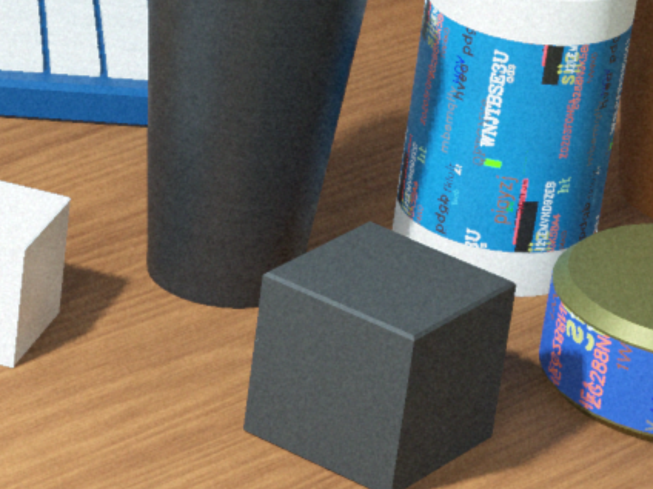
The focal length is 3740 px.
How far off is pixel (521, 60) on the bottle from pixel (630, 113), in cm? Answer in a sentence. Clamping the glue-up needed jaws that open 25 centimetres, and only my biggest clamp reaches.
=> I'd say 10.2 cm.
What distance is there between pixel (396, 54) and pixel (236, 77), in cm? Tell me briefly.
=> Around 23.9 cm.
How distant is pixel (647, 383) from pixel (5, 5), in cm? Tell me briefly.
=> Somewhere around 30.9 cm.
